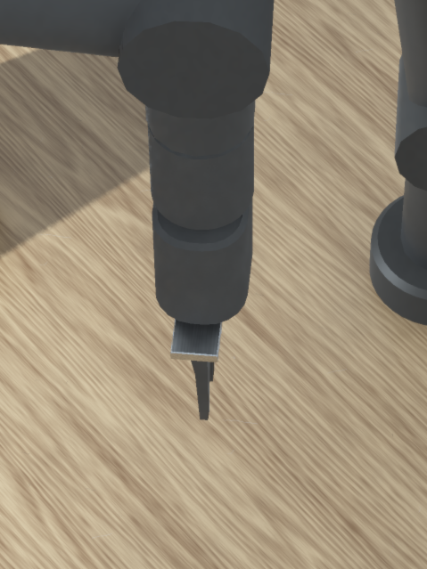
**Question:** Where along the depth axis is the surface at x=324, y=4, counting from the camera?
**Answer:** Approximately 195.7 centimetres

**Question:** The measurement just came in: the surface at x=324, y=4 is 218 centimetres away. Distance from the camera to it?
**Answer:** 218 centimetres

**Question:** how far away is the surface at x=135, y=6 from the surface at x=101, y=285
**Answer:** Approximately 71 centimetres

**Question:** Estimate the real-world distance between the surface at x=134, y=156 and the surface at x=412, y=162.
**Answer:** Approximately 29.3 centimetres

